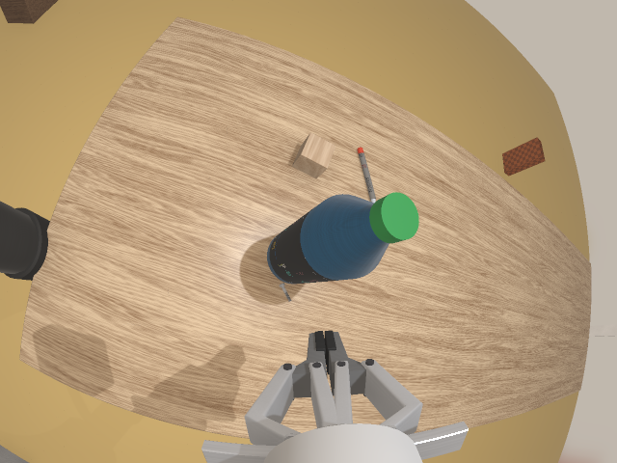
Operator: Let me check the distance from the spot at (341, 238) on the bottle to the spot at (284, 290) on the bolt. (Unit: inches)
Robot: Measured in 3D, the distance from the spot at (341, 238) on the bottle to the spot at (284, 290) on the bolt is 6.9 inches.
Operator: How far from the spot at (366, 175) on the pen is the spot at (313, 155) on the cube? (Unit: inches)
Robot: The Euclidean distance from the spot at (313, 155) on the cube to the spot at (366, 175) on the pen measures 4.1 inches.
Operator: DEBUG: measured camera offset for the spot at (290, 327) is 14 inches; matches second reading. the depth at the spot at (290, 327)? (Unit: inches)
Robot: The spot at (290, 327) has a depth from the camera of 14 inches.
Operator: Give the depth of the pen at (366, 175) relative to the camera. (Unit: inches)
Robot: The camera is separated from the pen at (366, 175) by 17.2 inches.
